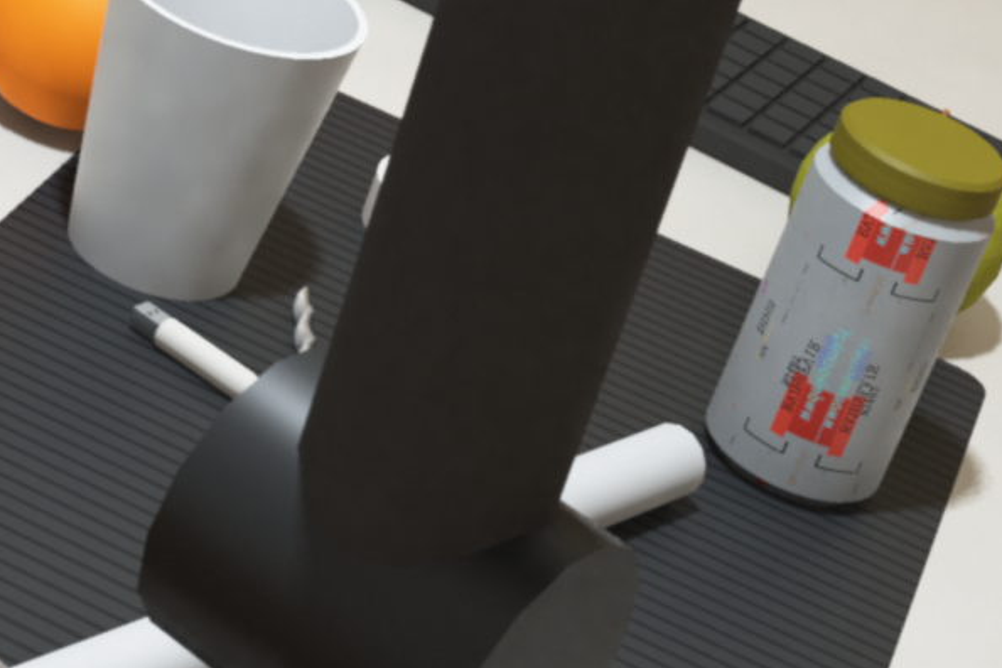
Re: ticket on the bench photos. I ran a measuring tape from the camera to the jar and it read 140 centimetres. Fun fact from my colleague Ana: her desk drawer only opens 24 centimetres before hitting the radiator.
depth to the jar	140 centimetres
